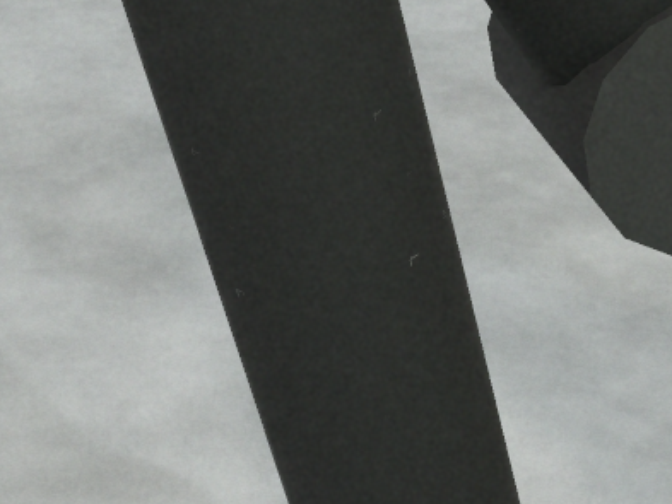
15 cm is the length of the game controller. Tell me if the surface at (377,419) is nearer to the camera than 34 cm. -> yes
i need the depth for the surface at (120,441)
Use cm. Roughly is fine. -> 59
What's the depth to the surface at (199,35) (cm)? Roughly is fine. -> 24
